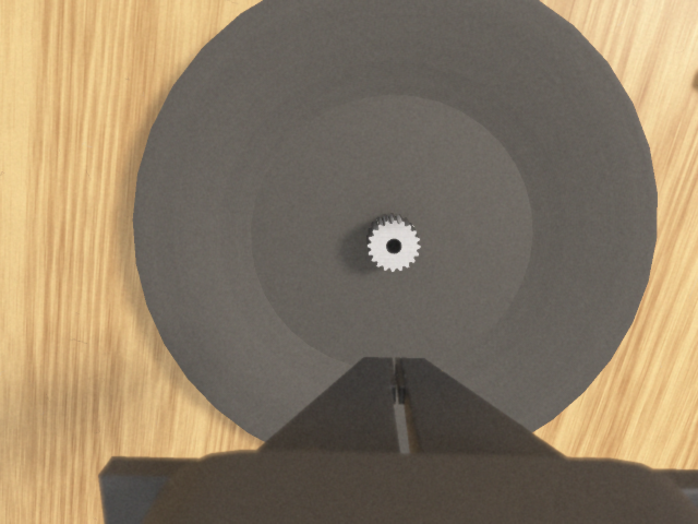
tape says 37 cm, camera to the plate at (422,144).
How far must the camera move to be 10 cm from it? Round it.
27 cm
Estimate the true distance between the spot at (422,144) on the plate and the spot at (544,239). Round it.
11 cm
